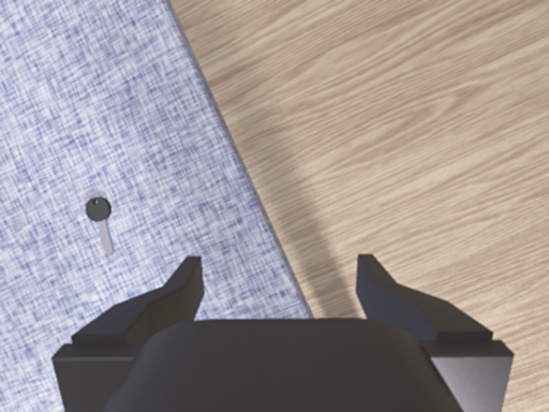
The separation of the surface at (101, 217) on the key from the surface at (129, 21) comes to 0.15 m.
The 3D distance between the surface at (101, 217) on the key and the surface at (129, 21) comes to 0.15 m.
